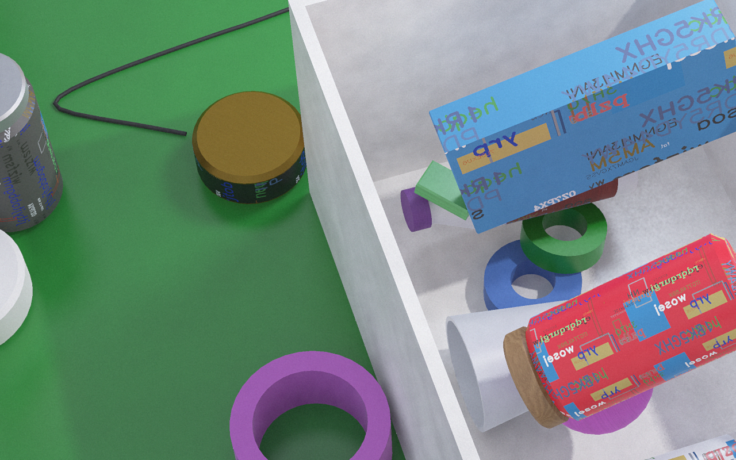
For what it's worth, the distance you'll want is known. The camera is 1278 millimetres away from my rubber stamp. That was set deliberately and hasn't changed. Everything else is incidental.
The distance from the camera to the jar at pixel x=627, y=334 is 970 millimetres.
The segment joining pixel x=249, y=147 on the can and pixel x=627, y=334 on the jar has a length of 386 millimetres.
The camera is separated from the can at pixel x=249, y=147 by 1251 millimetres.
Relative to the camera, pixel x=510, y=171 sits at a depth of 1082 millimetres.
